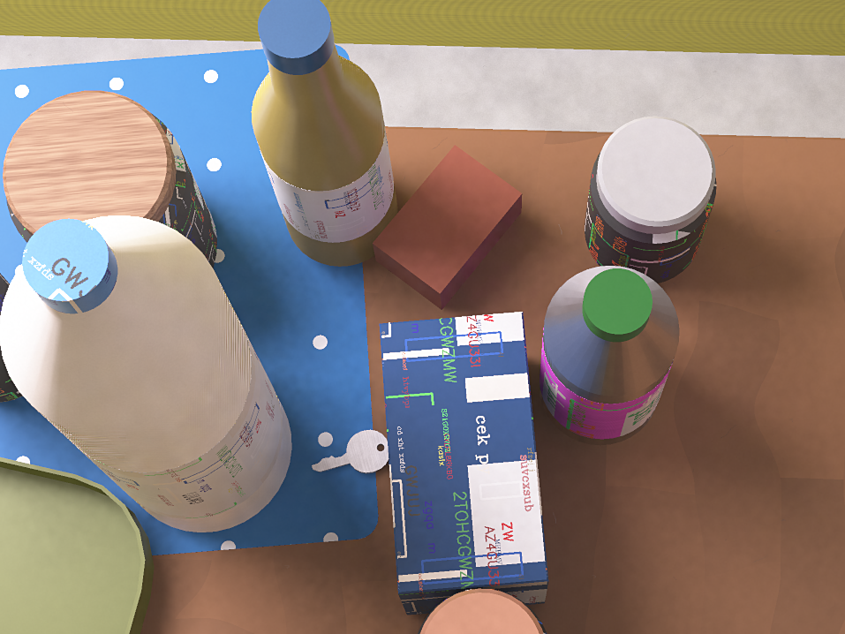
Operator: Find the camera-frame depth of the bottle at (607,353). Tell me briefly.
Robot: Around 79.4 centimetres.
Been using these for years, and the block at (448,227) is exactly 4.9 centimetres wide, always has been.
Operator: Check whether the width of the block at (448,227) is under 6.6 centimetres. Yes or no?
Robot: yes
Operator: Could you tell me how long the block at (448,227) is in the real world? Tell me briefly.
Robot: 7.3 centimetres end to end.
